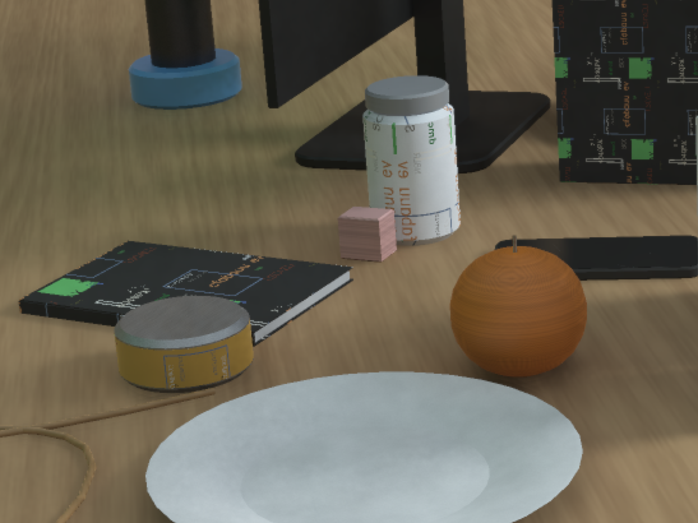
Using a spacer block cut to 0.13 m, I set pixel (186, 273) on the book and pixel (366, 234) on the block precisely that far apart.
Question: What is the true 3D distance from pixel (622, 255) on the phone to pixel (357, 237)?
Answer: 0.187 m

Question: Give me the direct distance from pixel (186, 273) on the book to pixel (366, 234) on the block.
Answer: 0.13 m

